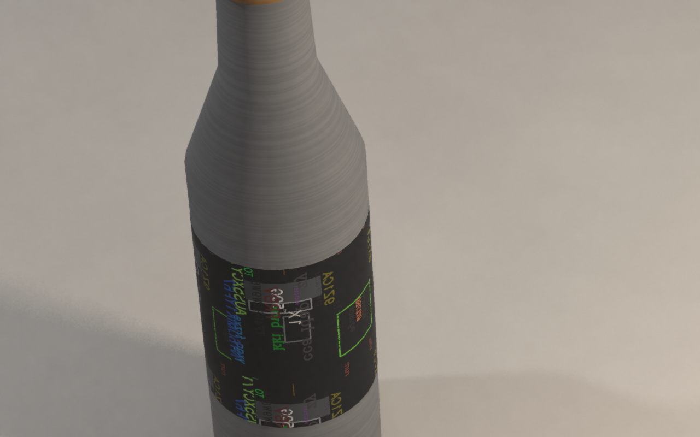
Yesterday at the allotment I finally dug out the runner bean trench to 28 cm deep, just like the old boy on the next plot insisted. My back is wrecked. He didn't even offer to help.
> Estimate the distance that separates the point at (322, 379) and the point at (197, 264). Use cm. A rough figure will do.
Estimated: 6 cm.
